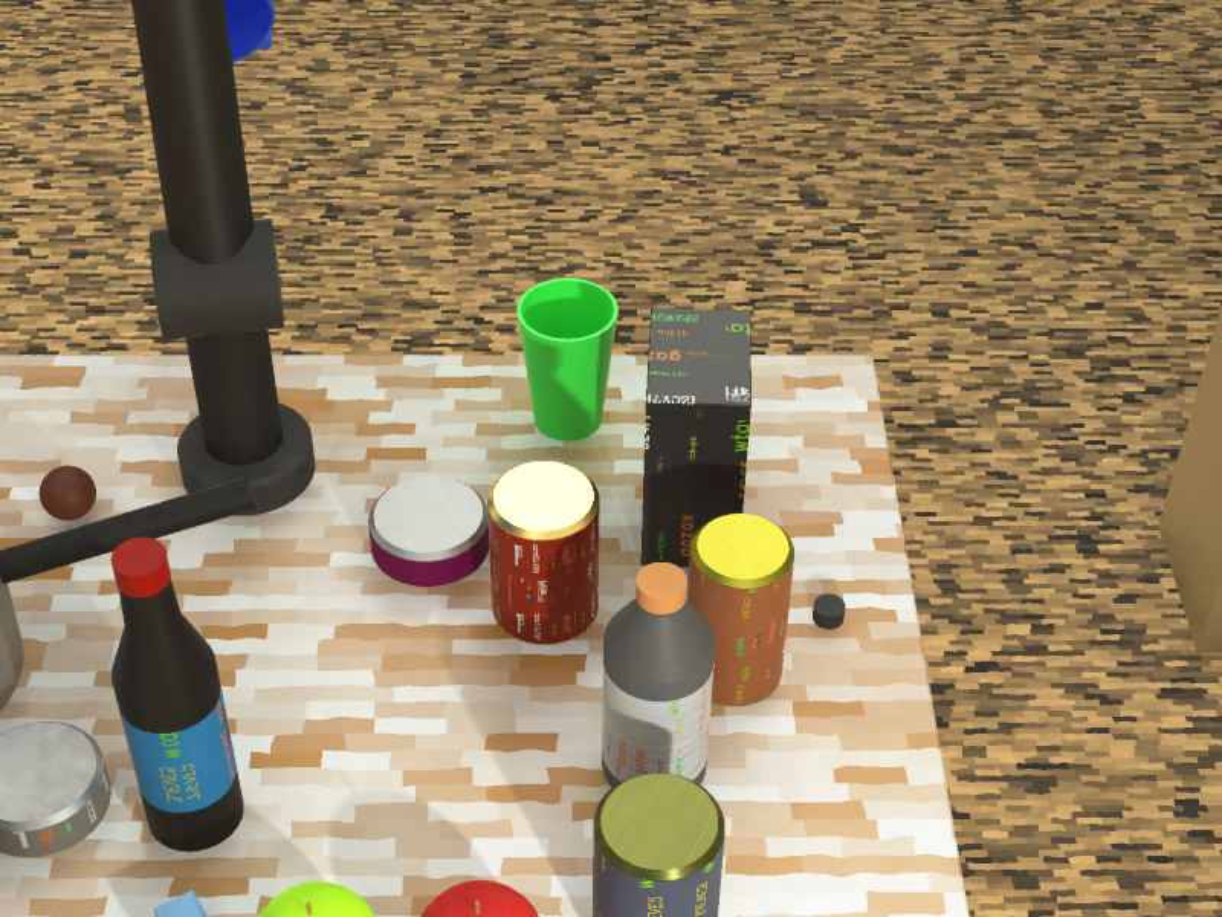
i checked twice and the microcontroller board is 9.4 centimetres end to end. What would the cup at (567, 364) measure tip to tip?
12.2 centimetres
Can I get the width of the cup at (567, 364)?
6.5 centimetres
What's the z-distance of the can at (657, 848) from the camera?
107.1 centimetres
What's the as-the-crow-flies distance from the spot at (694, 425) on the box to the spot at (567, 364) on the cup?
16.1 centimetres
